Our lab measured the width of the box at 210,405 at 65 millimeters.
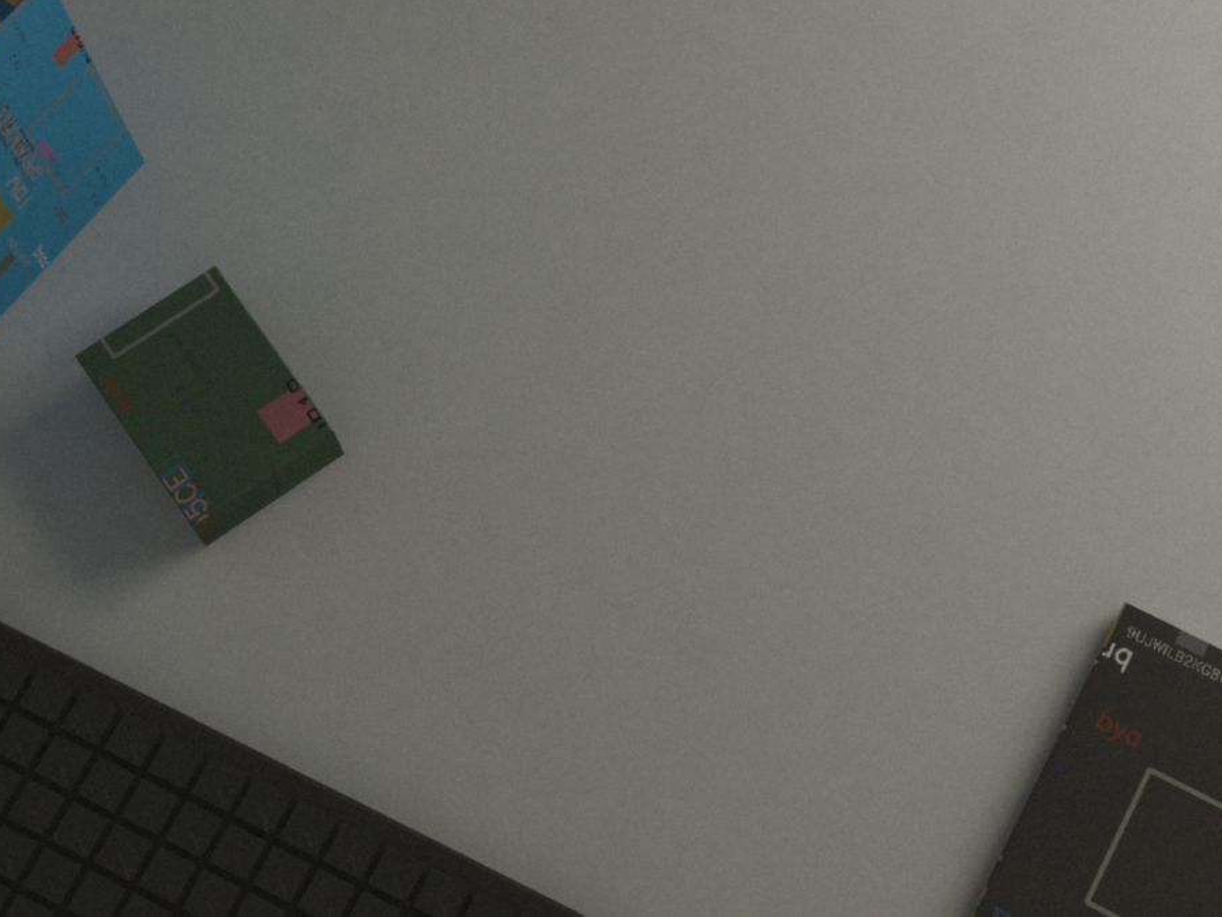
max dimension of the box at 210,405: 92 millimeters.
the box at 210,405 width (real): 65 millimeters.
